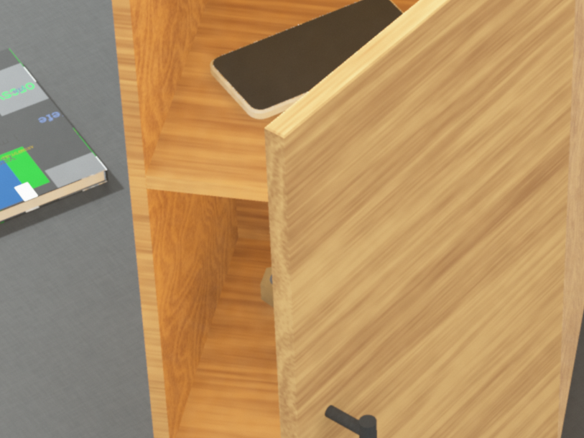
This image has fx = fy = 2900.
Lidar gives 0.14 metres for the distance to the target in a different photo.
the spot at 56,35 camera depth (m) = 2.54
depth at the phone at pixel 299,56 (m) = 2.04
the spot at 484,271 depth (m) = 1.84
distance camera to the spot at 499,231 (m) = 1.83
